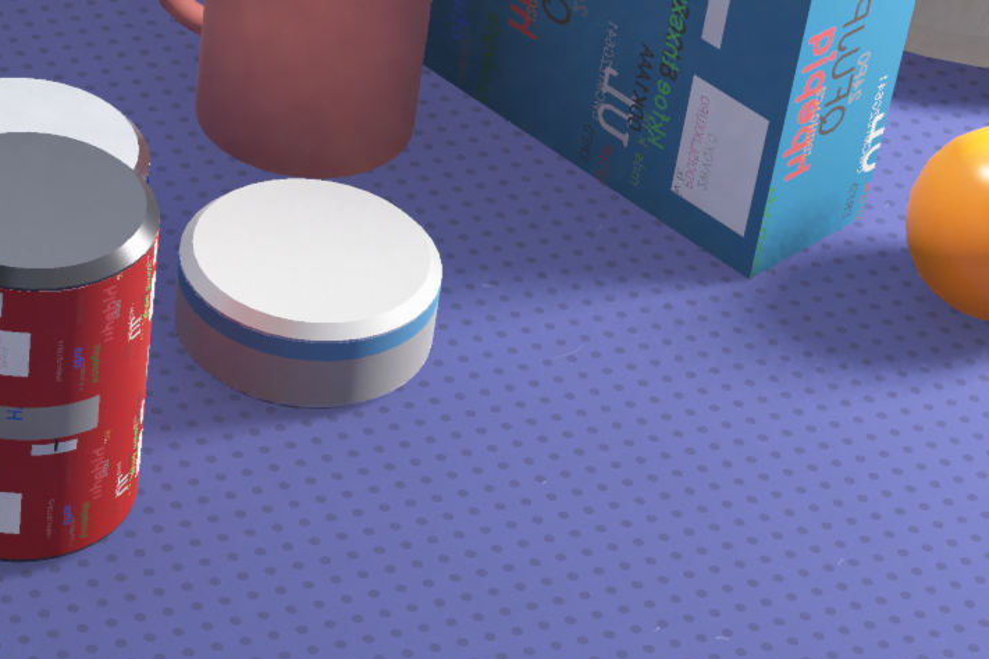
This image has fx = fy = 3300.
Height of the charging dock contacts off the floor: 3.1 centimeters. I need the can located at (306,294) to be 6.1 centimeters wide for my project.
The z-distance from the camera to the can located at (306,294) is 104.3 centimeters.
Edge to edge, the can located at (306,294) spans 8.3 centimeters.
